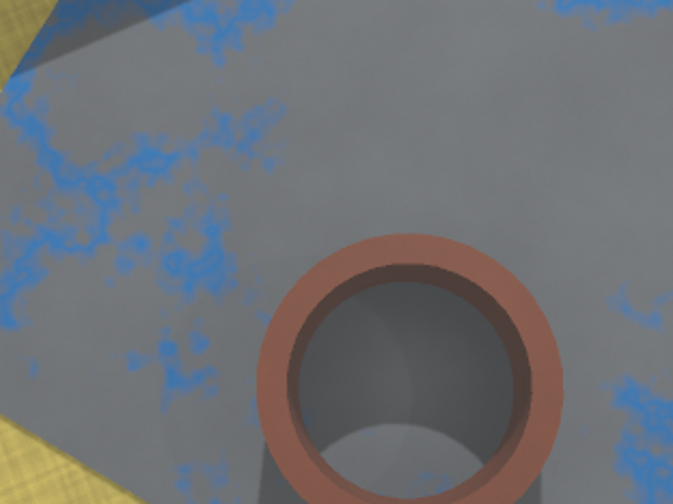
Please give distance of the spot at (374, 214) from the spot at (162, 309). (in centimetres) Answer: About 8.4 centimetres.
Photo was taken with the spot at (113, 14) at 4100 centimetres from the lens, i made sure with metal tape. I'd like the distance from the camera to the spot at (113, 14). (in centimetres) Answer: That 4100 centimetres doesn't fit this picture. I'd estimate 40.9 centimetres.
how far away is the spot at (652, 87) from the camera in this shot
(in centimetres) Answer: About 39.6 centimetres.
